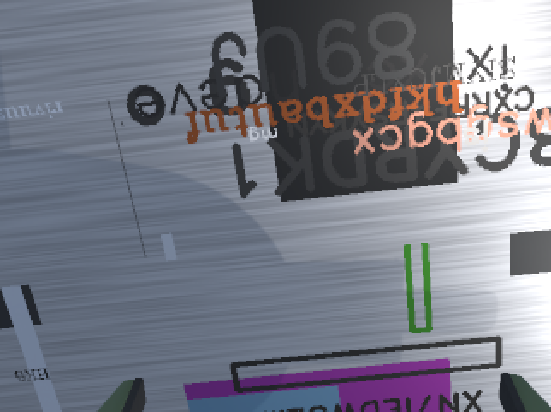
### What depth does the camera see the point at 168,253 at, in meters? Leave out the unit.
0.138

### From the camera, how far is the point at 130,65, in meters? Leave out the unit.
0.123

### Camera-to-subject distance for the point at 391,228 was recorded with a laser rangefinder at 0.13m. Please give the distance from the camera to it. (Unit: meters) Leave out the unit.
0.13

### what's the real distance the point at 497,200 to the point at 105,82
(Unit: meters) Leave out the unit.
0.081

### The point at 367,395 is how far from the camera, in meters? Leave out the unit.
0.146

